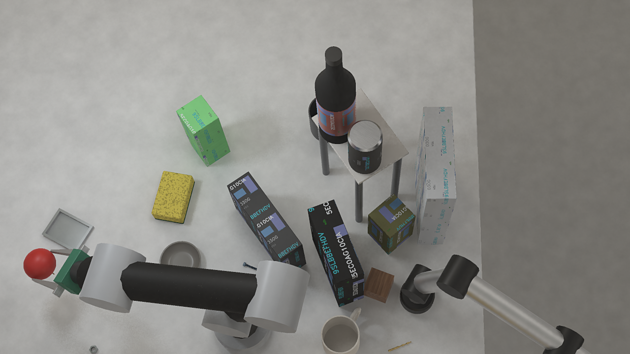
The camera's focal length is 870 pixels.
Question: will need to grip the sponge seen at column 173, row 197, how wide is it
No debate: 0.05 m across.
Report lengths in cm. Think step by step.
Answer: Actual size: about 5.0 cm (your figure)
There's nothing to calculate: the width is 5.0 cm.
